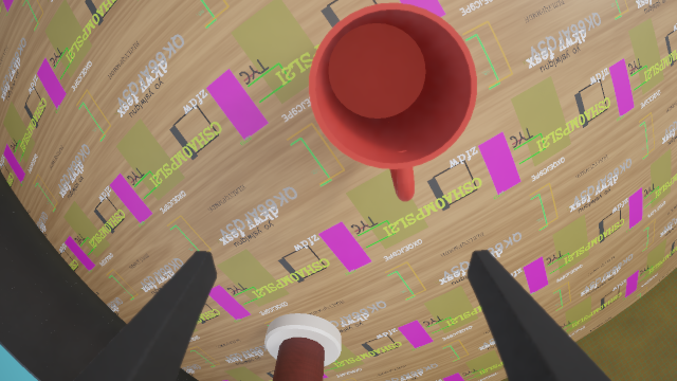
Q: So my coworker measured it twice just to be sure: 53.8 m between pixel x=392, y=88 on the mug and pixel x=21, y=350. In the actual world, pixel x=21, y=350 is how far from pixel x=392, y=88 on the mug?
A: I think there's been a mix-up: it looks like 53.8 cm, not 53.8 m.
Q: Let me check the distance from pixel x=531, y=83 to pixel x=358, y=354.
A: Estimated: 35.6 cm.
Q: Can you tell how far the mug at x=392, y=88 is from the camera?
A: The mug at x=392, y=88 sits about 22 cm away.
